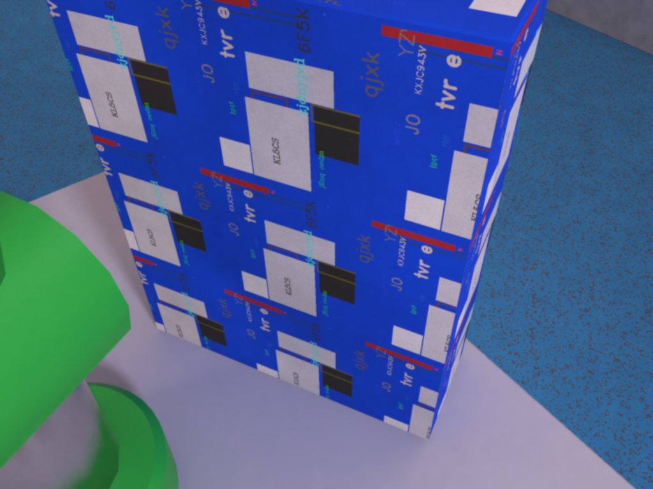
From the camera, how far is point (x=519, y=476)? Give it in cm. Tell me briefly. Estimated at 28.4 cm.
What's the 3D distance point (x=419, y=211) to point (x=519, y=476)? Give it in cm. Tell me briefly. About 15.4 cm, straight-line.
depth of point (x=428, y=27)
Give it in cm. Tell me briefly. 16 cm.
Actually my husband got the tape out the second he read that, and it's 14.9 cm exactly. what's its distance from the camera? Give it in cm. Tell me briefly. Depth: 14.9 cm.
